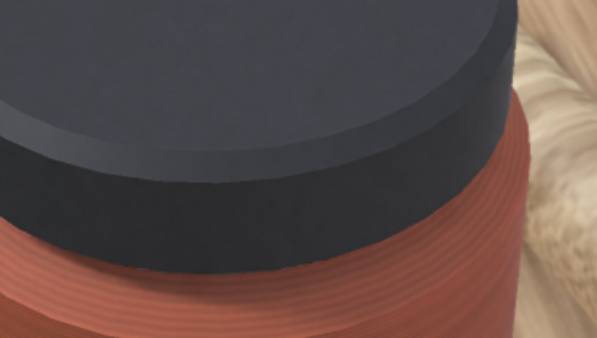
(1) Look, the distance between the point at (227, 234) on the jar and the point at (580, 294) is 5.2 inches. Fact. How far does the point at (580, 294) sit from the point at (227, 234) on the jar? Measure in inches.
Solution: 5.2 inches
